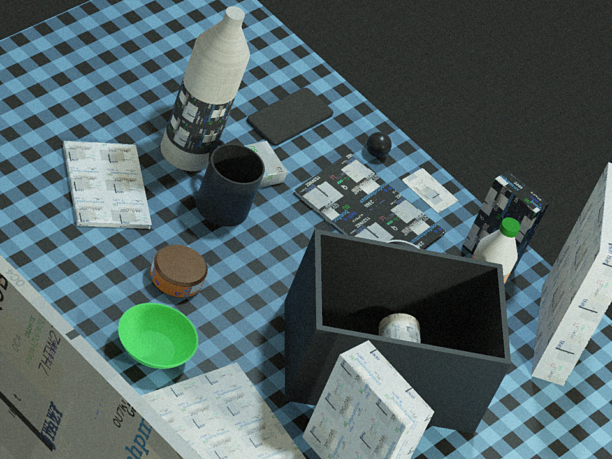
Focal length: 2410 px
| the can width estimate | 8 cm |
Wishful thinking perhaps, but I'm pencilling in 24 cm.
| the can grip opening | 8 cm |
